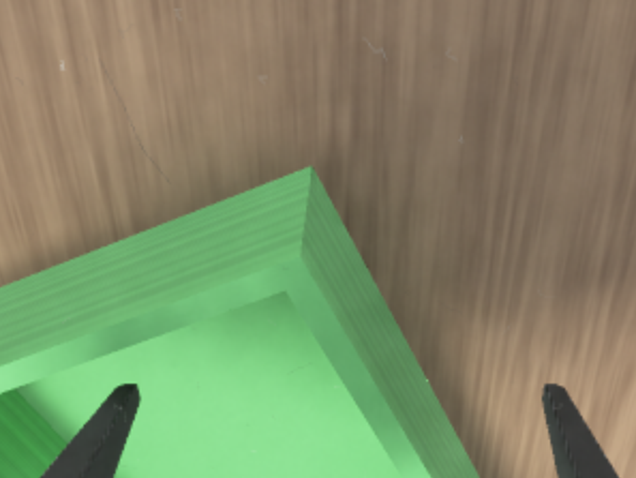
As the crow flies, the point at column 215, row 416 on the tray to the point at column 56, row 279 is 4.9 cm.
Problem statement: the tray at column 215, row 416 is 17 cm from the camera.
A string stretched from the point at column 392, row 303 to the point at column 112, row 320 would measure 5.9 cm.
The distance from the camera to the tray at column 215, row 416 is 17 cm.
